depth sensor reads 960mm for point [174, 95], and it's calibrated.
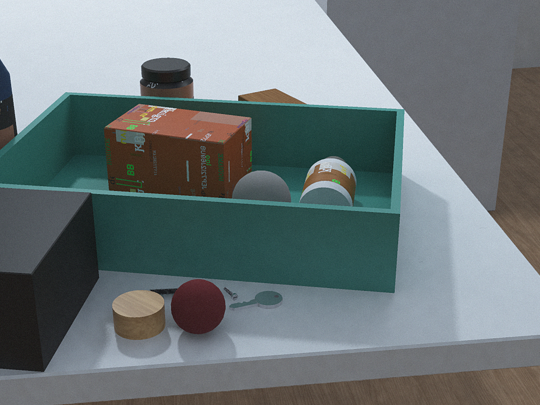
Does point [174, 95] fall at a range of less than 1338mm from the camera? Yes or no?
yes
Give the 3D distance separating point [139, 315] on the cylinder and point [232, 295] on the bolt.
86mm
